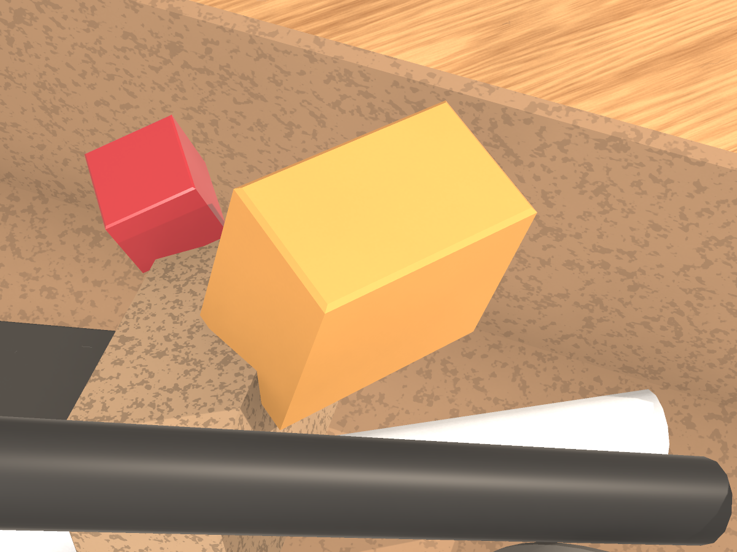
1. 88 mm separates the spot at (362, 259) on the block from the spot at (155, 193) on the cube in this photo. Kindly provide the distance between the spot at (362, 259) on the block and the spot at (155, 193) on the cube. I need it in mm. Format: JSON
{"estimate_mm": 88}
